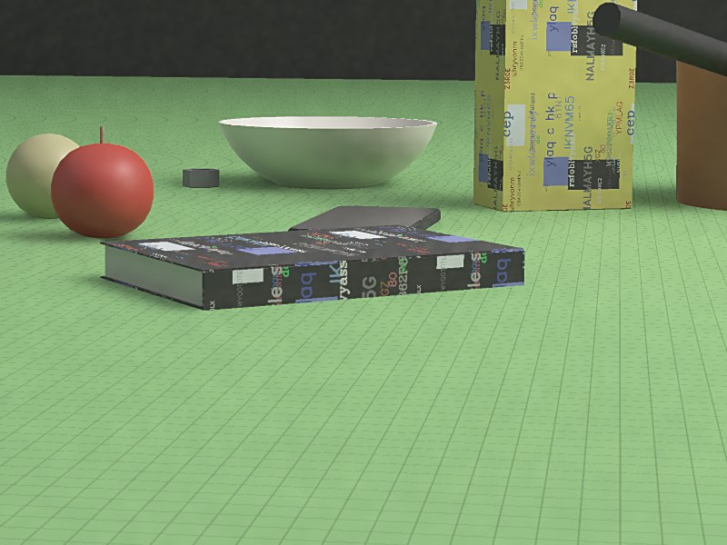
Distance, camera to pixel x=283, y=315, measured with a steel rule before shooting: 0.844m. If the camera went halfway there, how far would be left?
0.422m
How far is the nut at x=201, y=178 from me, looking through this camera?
1.474m
